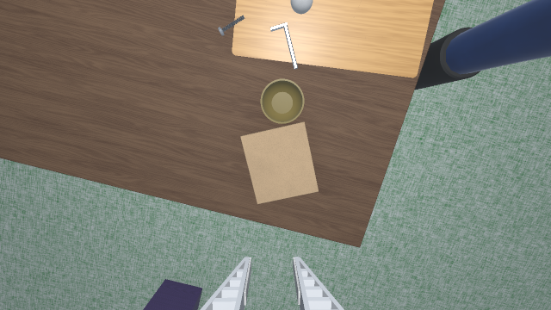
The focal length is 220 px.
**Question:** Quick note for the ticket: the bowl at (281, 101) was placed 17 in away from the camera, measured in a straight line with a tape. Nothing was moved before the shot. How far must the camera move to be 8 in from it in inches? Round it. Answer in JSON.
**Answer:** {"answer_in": 9}

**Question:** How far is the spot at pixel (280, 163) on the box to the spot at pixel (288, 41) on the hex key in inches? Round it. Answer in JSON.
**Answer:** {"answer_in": 9}

